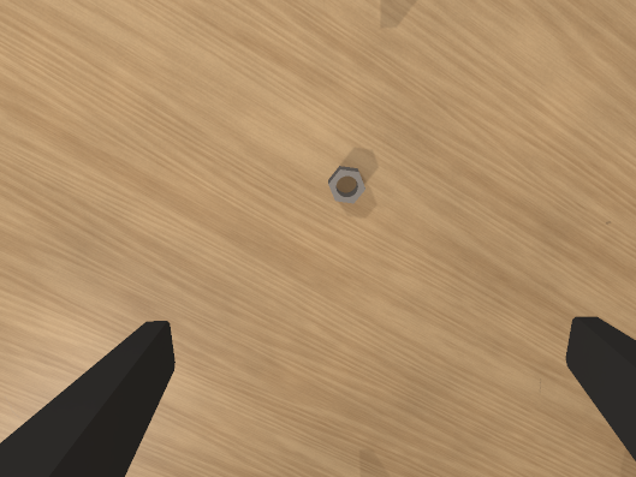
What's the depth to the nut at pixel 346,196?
That's 7.2 inches.
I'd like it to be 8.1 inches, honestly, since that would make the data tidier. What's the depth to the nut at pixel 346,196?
About 7.2 inches.
